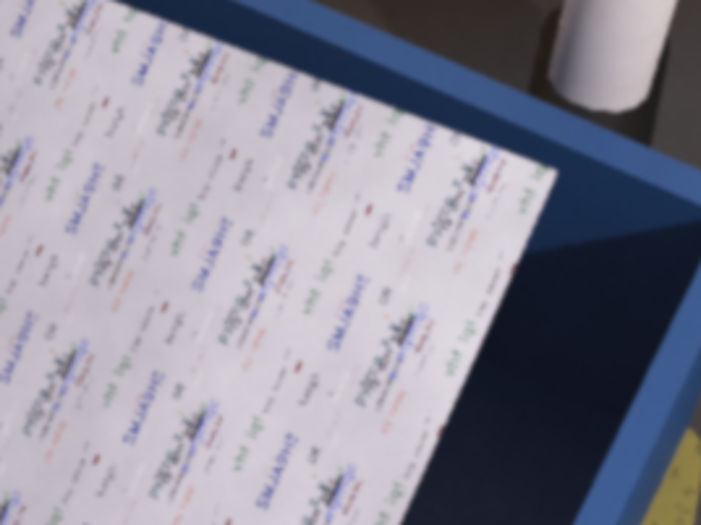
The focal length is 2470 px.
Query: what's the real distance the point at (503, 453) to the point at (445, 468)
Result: 26 mm
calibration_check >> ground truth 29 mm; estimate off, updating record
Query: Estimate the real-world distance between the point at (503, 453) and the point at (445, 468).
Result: 29 mm
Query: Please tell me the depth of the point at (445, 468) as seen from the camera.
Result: 1184 mm
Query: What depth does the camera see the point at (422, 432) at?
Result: 890 mm
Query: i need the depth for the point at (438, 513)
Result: 1174 mm
